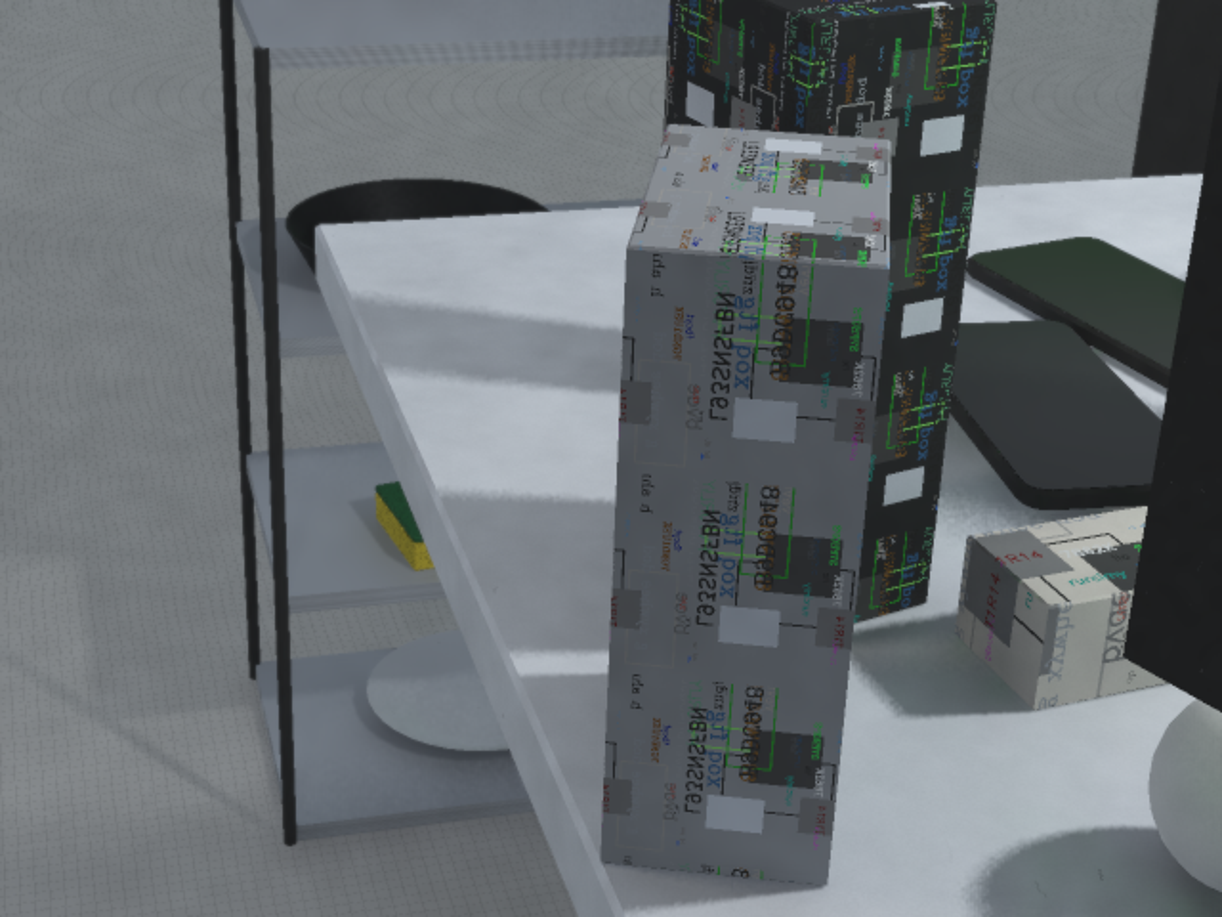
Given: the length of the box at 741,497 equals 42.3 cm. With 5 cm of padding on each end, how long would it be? 52.3 cm
